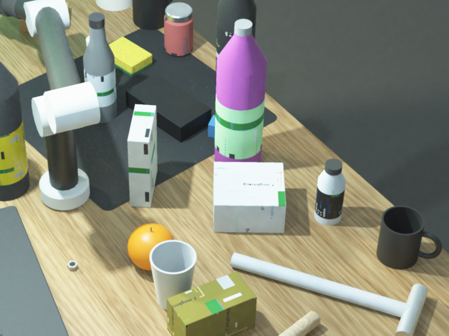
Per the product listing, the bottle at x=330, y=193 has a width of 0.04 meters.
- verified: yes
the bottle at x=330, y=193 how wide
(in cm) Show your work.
Physical size ≈ 4.0 cm (from the question)
So the width is 4.0 cm.
